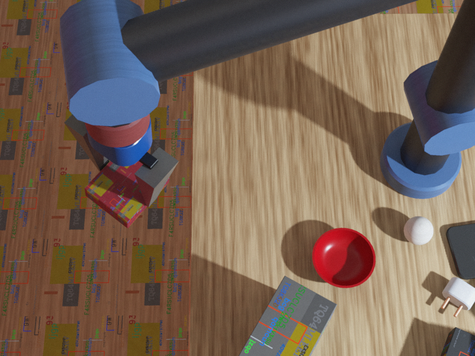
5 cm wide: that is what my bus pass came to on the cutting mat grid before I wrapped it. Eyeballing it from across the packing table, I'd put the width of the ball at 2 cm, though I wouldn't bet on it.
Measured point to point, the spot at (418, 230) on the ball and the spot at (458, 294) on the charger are 10 cm apart.
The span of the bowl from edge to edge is 8 cm.
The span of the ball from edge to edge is 4 cm.
